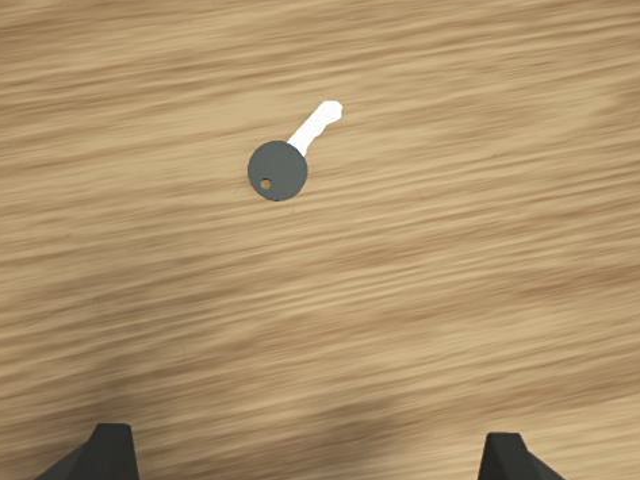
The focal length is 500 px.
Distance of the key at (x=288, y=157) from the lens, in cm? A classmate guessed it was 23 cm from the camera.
18.9
